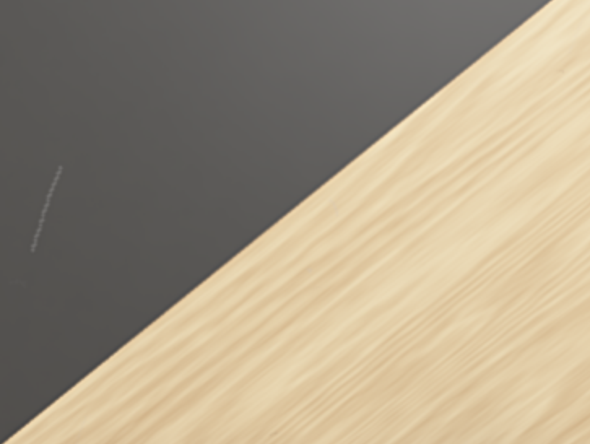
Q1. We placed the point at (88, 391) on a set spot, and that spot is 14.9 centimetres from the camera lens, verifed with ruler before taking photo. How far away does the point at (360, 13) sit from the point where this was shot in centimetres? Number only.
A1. 13.7

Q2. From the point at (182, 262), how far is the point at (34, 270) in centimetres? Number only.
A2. 3.2

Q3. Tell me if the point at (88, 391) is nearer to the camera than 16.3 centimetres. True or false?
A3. True

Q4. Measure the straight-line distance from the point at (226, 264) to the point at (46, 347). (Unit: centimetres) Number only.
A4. 4.3

